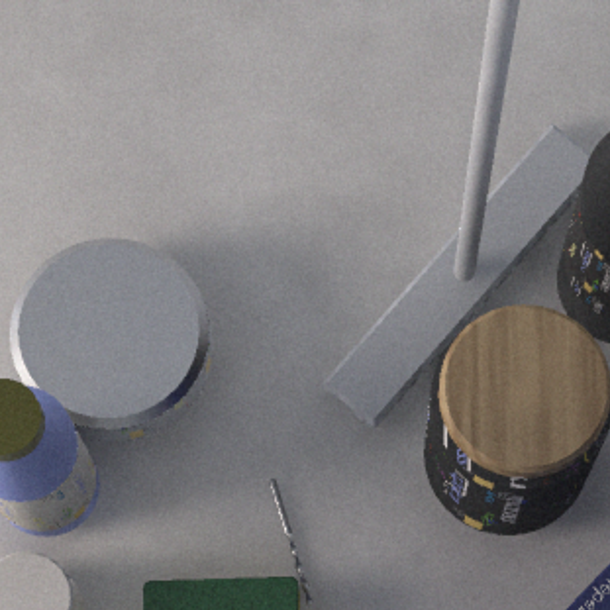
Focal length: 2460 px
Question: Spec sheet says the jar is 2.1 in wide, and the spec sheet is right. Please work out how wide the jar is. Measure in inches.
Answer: 2.1

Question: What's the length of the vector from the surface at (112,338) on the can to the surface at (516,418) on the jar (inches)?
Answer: 6

